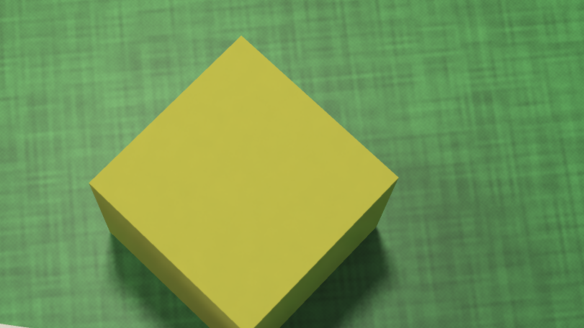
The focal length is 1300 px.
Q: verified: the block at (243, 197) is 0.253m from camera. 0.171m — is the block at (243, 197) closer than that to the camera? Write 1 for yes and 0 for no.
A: 0
